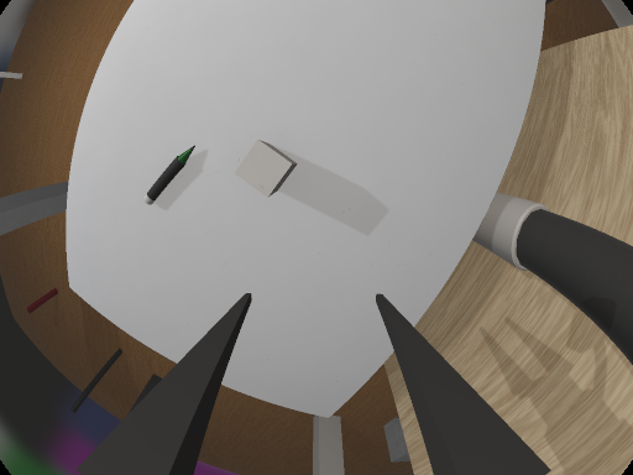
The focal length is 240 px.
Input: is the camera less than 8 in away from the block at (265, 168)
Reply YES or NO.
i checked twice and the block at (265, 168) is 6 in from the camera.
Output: YES
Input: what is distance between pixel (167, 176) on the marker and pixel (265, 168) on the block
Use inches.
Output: 4 in
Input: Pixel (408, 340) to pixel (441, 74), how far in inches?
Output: 9 in
